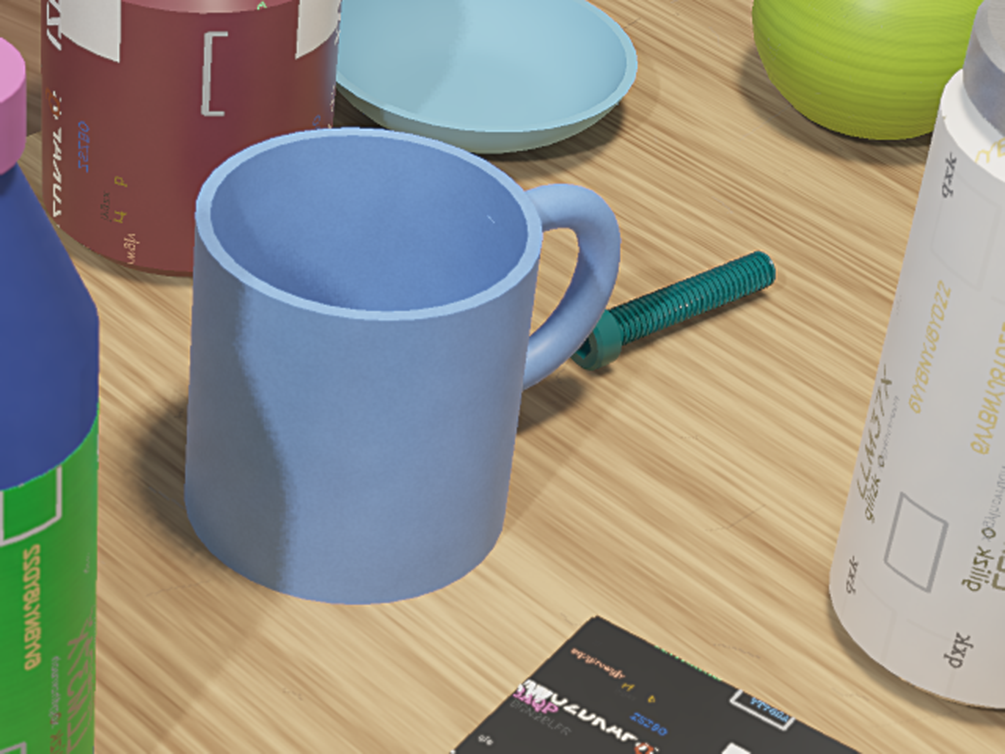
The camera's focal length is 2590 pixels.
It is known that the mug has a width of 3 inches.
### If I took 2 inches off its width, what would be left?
1 inch

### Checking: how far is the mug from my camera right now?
roughly 22 inches

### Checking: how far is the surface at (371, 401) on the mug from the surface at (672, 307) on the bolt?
roughly 6 inches

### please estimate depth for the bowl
roughly 31 inches

